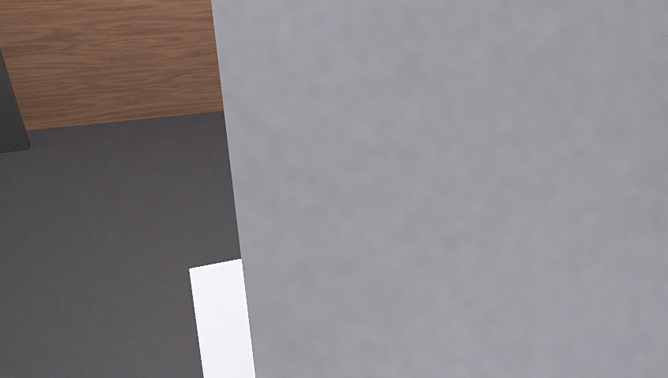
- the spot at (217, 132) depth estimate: 337.1 centimetres
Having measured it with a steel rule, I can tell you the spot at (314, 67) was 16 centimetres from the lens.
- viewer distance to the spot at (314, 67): 16 centimetres
